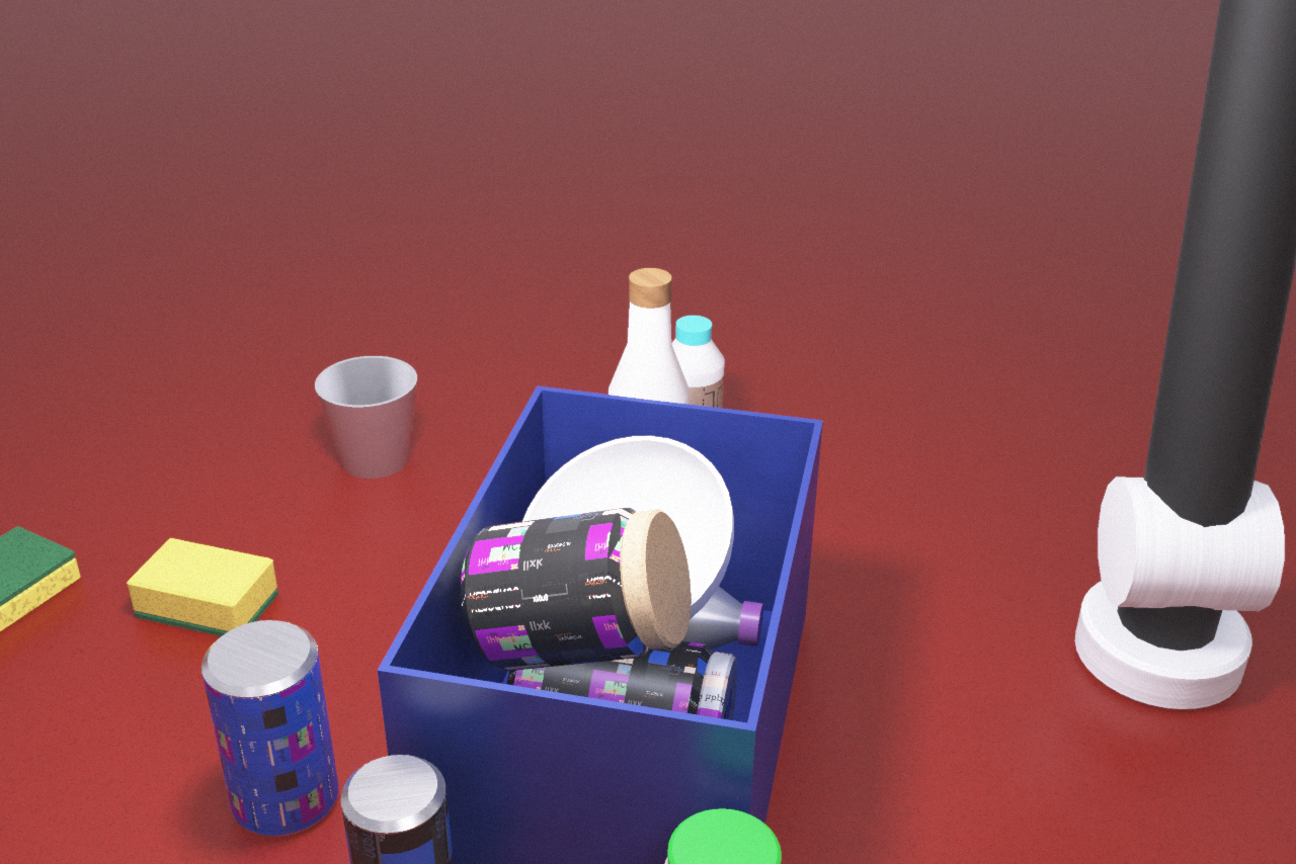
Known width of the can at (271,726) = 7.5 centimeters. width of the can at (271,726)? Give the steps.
Physical size ~ 7.5 cm (given)
No estimate is needed, so the answer is 7.5 cm.
